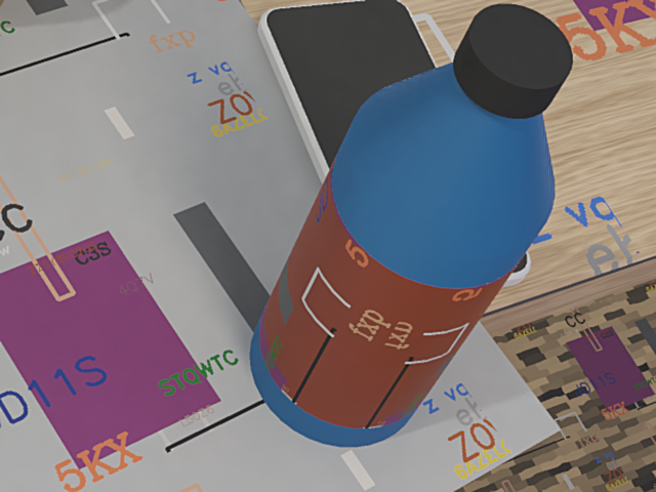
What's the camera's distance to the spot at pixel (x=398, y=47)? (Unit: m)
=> Along the camera's viewing axis, the spot at pixel (x=398, y=47) is 0.64 metres out.
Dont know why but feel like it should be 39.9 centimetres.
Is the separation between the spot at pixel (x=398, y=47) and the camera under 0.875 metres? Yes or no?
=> yes
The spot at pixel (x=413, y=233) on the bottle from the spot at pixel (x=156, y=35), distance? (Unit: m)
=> The direct distance between the spot at pixel (x=413, y=233) on the bottle and the spot at pixel (x=156, y=35) works out to 0.221 metres.
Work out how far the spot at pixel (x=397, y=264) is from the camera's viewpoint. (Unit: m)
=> The spot at pixel (x=397, y=264) has a depth from the camera of 0.447 metres.
